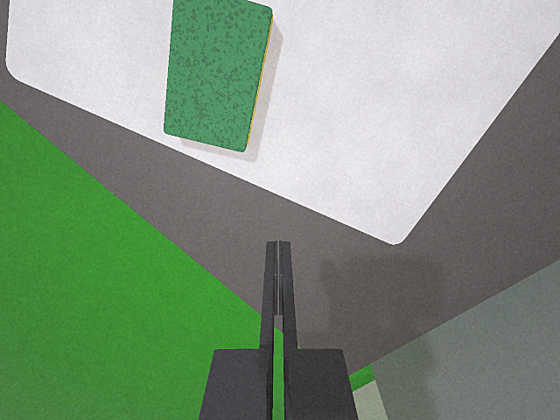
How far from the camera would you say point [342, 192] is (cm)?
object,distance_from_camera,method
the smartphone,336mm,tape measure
27.1cm

